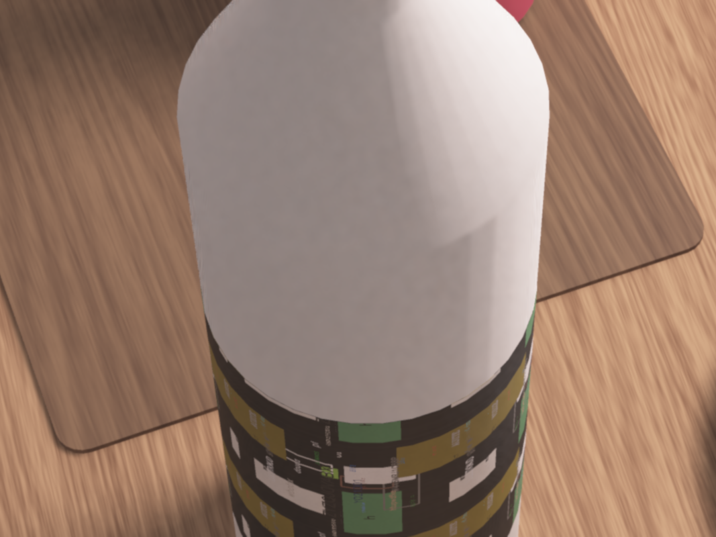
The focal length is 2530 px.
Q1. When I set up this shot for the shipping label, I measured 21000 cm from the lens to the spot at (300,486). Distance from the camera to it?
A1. That 21000 cm doesn't fit this picture. I'd estimate 68 cm.

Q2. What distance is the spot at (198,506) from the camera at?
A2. 80.2 cm

